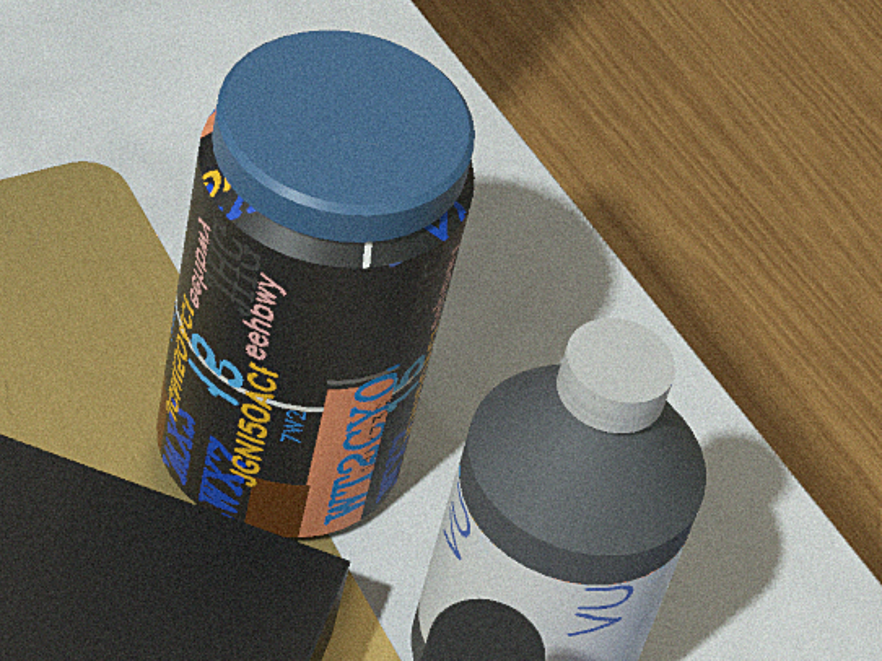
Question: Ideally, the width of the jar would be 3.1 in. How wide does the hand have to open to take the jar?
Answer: Approx. 3 in.

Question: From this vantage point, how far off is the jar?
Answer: Approx. 29.5 in.

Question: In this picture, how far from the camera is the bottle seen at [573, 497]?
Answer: Approx. 28.8 in.

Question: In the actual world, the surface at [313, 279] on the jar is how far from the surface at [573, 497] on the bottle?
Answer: Approx. 3.7 in.

